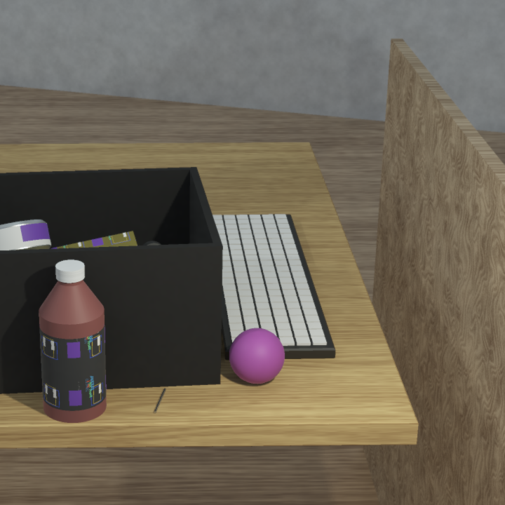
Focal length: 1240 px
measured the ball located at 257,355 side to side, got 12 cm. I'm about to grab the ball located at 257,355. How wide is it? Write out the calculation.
Actual size = 12.0 cm (from the question)
So the width is 12.0 cm.
